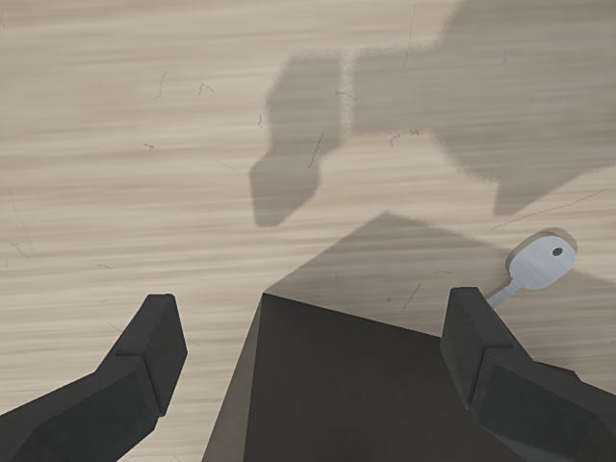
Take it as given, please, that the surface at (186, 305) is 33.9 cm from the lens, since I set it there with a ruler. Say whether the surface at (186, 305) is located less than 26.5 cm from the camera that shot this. No
